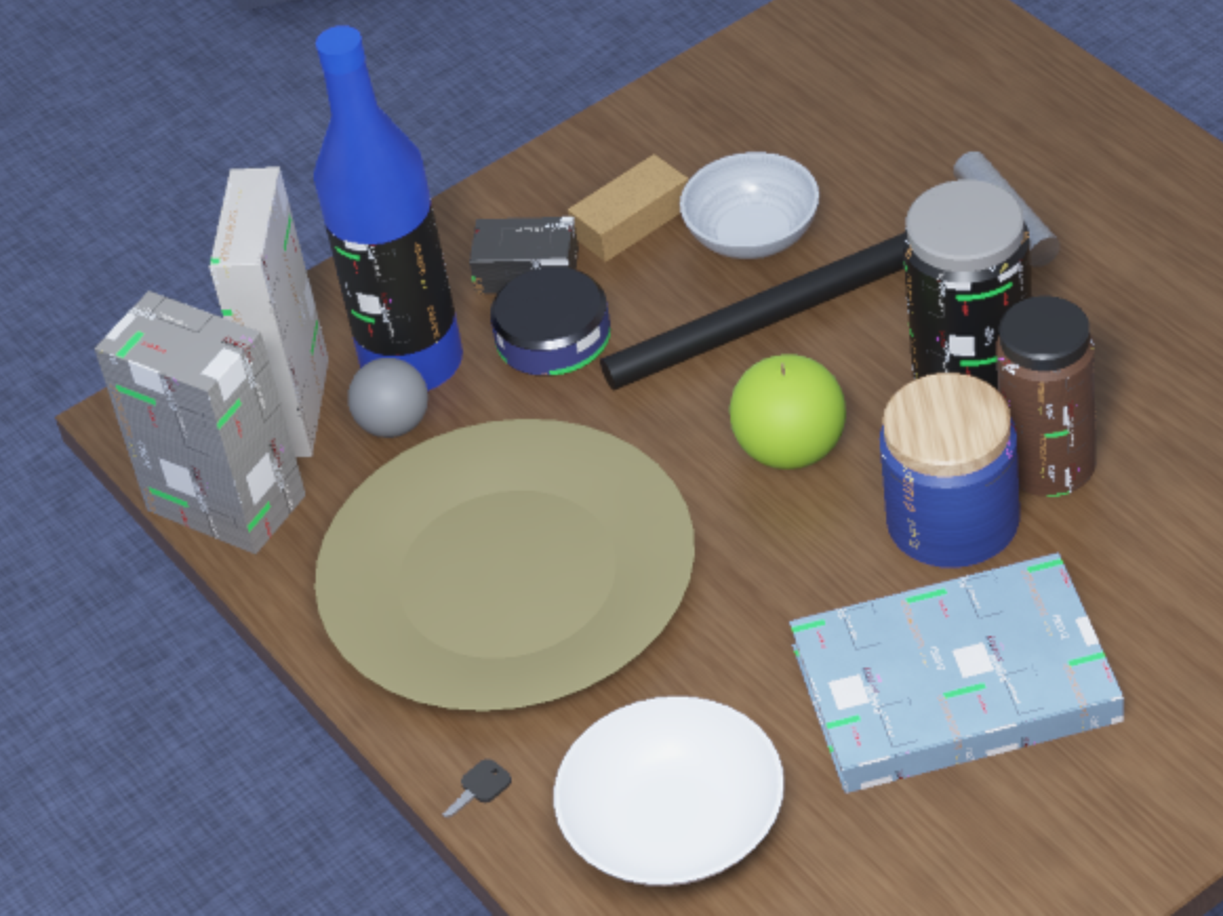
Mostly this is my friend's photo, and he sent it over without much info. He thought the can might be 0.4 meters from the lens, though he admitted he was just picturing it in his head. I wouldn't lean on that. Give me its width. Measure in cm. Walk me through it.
Distance from the camera ≈ 228.1 cm
Edge pixels: (491, 322), (609, 322)
Apparent size = 609 - 491 = 118 px
Focal length ≈ 3180 px
Real size = distance from the camera × apparent size / focal length = 228.1 × 118 / 3180 = 8.5 cm
